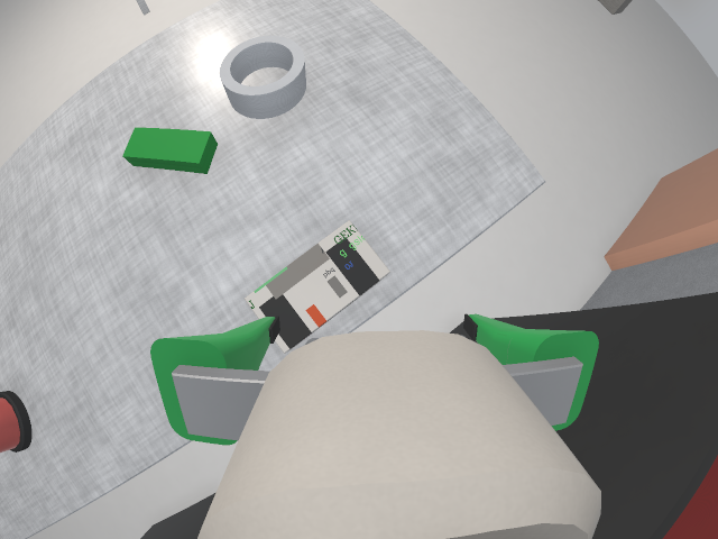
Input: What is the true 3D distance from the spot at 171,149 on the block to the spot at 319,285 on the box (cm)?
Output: The 3D distance between the spot at 171,149 on the block and the spot at 319,285 on the box comes to 23.4cm.
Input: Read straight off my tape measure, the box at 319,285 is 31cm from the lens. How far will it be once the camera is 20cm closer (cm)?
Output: That would be 11cm.
